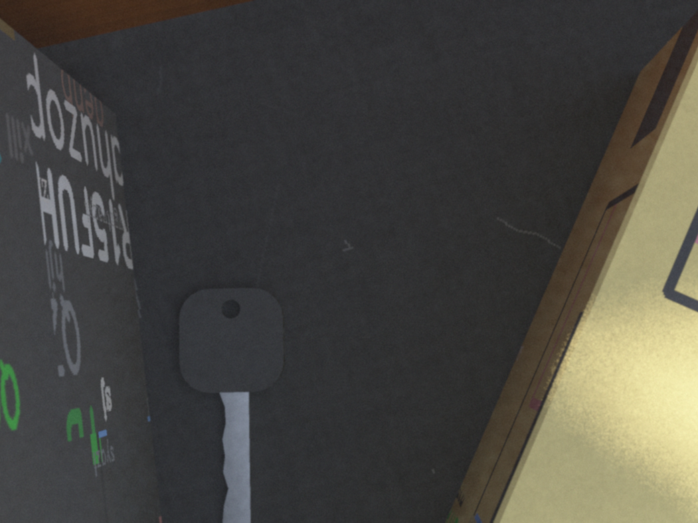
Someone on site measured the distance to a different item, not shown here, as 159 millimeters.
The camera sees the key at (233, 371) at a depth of 243 millimeters.
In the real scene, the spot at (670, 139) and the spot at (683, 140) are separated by 2 millimeters, point to point.
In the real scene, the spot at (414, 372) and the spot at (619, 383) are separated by 73 millimeters, point to point.
